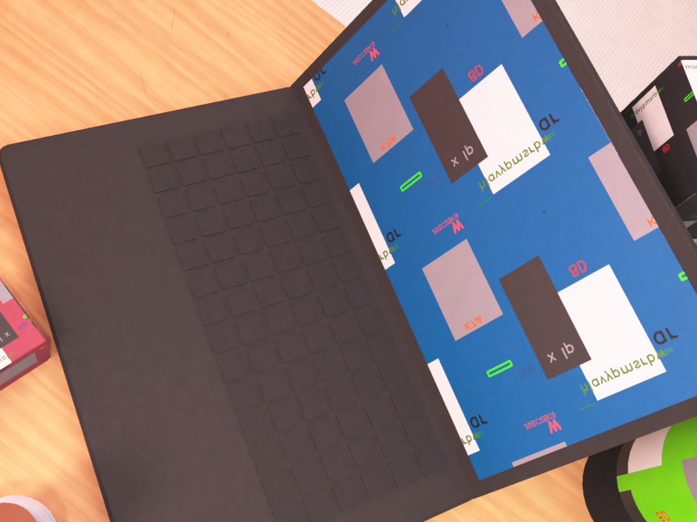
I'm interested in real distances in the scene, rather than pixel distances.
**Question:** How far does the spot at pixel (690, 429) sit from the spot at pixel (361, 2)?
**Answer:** About 1.567 metres

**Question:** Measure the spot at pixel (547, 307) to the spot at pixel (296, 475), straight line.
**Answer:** About 0.175 metres

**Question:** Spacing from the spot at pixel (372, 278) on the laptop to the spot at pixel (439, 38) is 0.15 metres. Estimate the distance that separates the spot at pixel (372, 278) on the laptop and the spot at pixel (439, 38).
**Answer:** 0.15 metres

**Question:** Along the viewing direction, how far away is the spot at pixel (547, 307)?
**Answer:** About 0.42 metres

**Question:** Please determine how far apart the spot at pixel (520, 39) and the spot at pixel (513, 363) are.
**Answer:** About 0.173 metres

